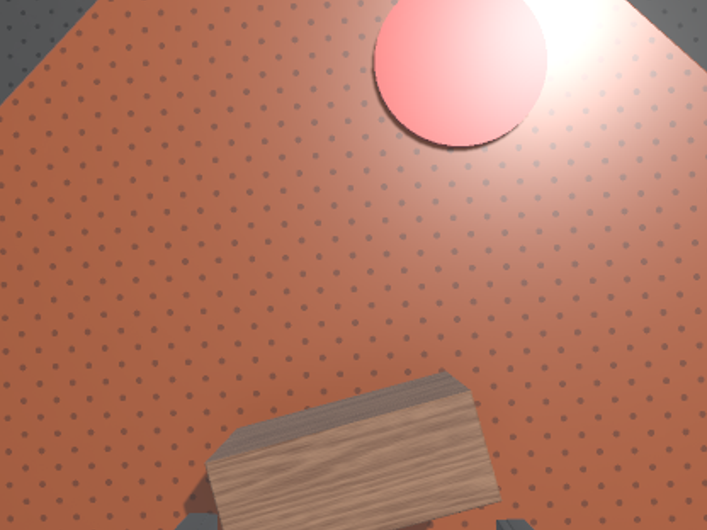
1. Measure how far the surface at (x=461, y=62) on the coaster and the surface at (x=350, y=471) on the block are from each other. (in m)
0.228
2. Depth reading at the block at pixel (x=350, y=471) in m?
0.254
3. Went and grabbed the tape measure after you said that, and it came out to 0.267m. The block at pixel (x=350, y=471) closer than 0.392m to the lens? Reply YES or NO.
YES
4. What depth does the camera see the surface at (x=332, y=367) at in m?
0.347
